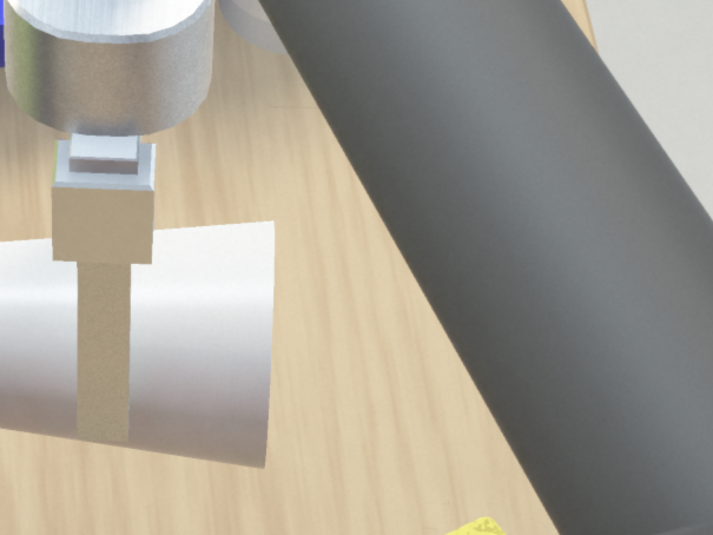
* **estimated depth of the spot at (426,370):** 45 inches
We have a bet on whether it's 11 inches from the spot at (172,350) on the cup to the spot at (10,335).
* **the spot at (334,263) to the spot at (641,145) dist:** 26 inches
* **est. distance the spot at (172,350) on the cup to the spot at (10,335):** 2 inches
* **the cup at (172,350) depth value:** 37 inches
